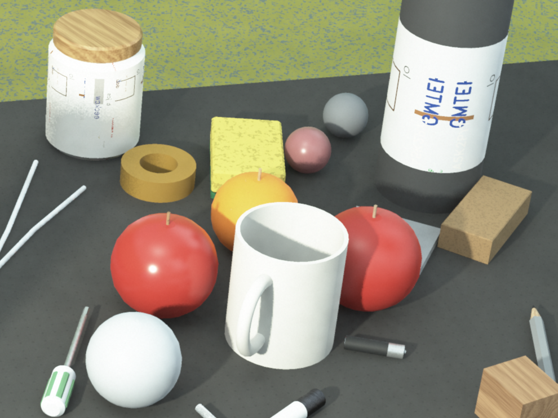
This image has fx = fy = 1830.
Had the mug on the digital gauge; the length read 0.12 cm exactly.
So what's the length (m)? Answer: Roughly 0.12 metres. The 0.12 cm figure must have the wrong number or unit.
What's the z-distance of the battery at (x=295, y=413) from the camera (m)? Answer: 1.27 metres
